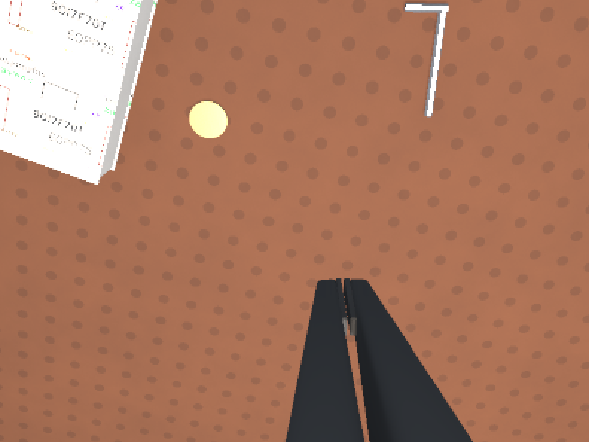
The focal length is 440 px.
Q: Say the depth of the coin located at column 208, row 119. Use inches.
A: 11.5 in, roughly.
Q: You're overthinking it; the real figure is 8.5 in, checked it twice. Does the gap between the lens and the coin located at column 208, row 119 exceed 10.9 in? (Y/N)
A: N
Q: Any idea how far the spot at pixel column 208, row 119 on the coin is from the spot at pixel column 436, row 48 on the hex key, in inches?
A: 4.5 in
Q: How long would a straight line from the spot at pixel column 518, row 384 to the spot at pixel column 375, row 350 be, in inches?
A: 11.1 in
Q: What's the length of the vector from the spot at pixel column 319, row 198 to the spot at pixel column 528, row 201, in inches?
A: Straight line: 4.4 in.
